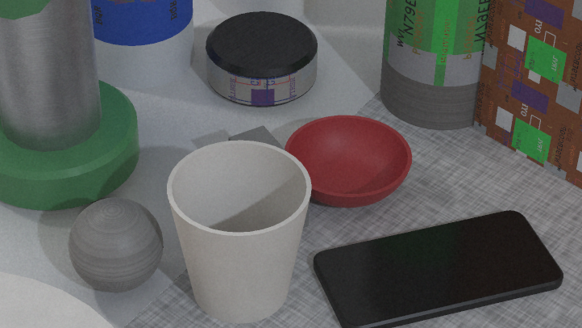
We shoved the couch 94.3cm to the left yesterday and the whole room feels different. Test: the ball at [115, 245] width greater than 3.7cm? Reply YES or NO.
YES
